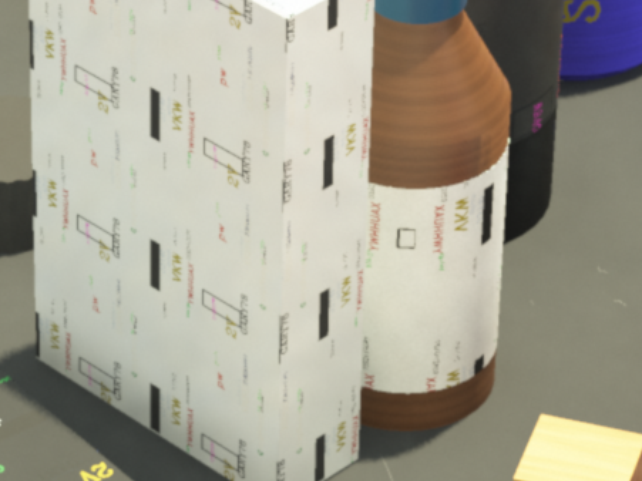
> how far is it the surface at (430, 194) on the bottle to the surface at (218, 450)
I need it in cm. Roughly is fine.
Around 10 centimeters
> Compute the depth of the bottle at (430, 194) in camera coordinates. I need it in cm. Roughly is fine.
Around 125 centimeters
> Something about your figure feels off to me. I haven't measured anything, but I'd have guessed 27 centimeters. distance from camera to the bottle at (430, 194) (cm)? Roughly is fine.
Around 125 centimeters
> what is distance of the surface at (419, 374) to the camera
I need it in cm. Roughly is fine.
Around 129 centimeters
